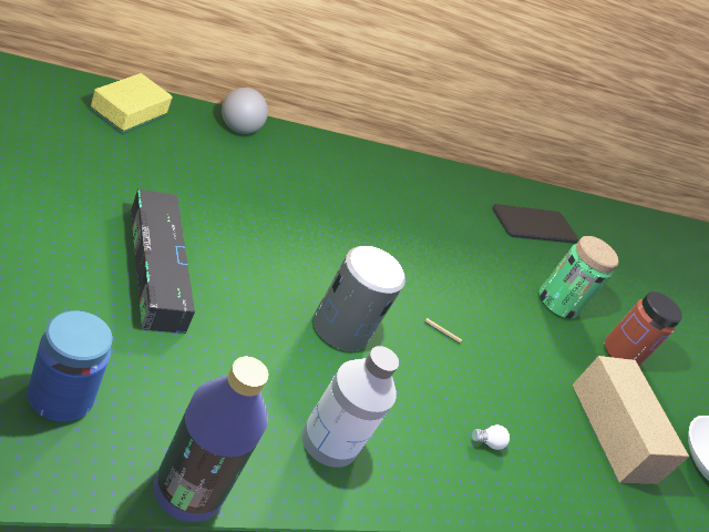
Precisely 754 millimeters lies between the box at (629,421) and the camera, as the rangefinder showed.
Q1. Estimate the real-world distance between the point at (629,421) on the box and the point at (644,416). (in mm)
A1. approx. 18 millimeters

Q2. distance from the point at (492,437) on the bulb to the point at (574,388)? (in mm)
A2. approx. 156 millimeters

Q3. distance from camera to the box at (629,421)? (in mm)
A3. 754 millimeters

